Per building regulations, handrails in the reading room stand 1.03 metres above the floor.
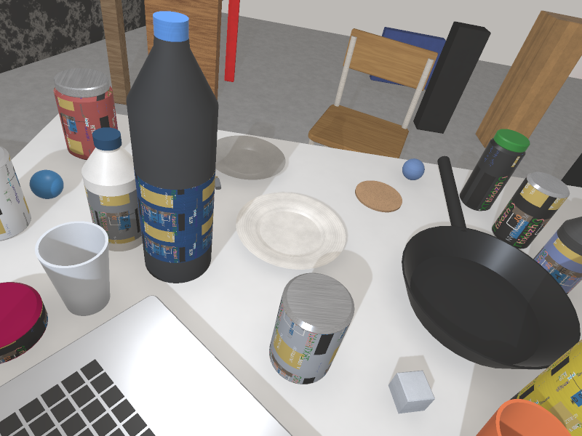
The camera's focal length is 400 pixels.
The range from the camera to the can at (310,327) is 0.37 metres.
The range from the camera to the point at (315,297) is 0.39 metres.
